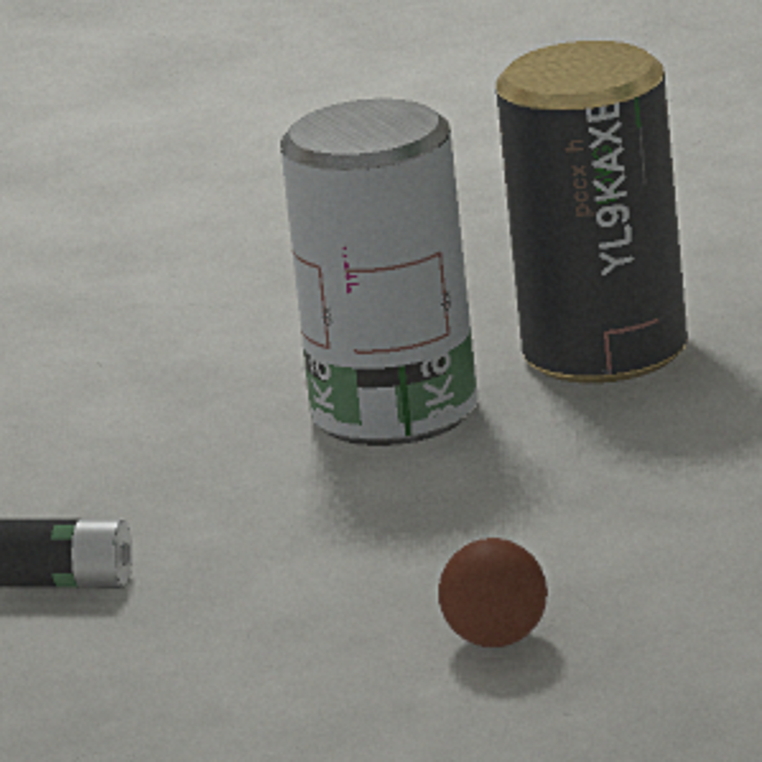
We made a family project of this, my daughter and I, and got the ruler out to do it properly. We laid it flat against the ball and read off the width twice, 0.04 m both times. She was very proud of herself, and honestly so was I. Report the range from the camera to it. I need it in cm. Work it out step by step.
Physical span: about 4.0 cm (from the question)
Endpoints: (439, 592), (546, 592)
Apparent span = 546 - 439 = 107 px
Focal length: about 7070 px
Distance from the camera = focal length * physical span / apparent span = 7070 * 4.0 / 107 = 264.3 cm
